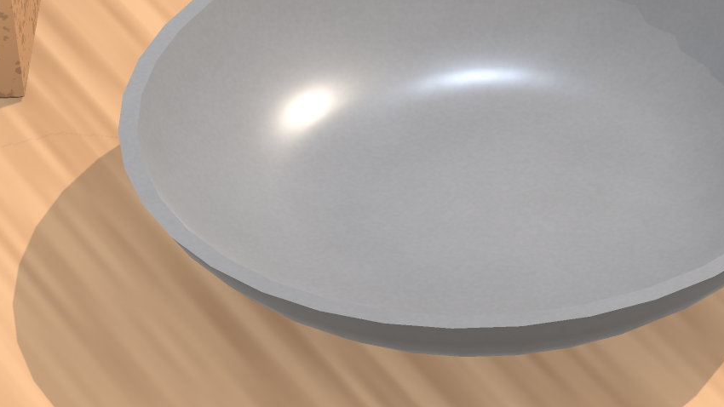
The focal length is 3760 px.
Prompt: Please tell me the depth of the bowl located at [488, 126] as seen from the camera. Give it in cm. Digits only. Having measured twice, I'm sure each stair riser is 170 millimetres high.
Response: 61.9

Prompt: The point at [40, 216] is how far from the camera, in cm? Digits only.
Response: 61.3

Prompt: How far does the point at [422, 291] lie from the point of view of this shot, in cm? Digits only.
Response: 58.4

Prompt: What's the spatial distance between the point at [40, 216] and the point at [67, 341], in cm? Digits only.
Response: 3.4

